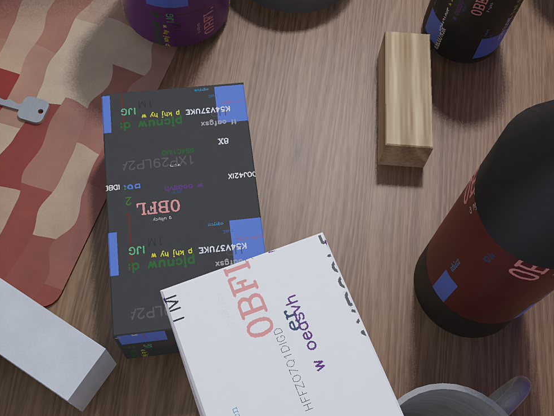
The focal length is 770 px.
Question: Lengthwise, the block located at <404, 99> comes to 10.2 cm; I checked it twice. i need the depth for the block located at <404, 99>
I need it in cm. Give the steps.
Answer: Real size = 10.2 cm (your figure)
Endpoints: (405, 32), (405, 166)
Size in pixels = 166 − 32 = 134 px
Depth = focal length × real size / size in pixels = 770 × 10.2 / 134 = 58.6 cm
